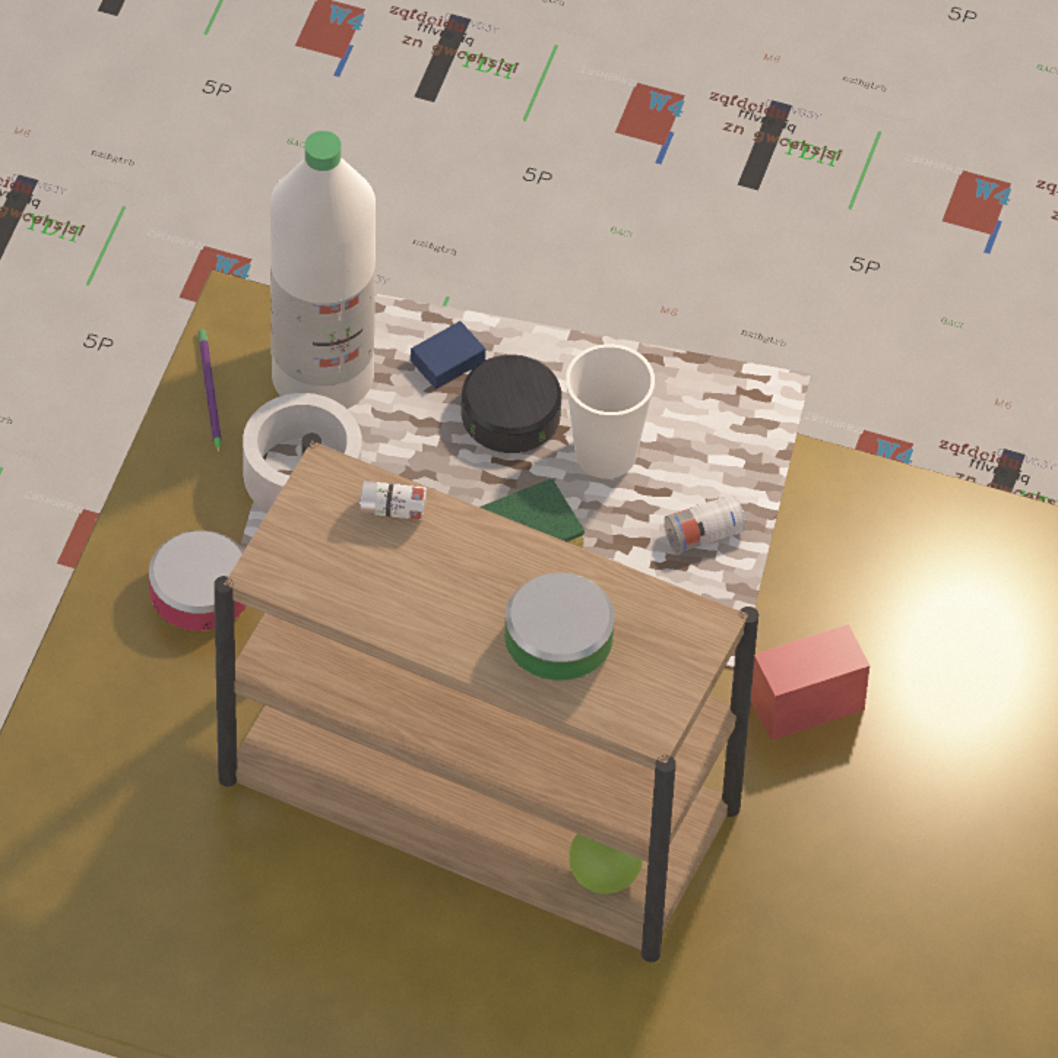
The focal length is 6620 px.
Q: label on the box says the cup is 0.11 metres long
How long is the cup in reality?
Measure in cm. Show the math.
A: Actual span = 11.0 cm (given)
There's nothing to calculate: the length is 11.0 cm.
